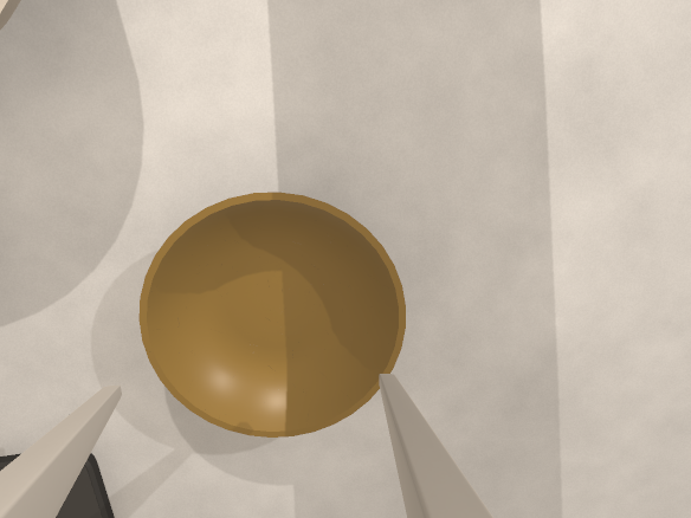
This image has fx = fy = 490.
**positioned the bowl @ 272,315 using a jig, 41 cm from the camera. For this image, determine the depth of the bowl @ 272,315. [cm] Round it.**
41 cm.

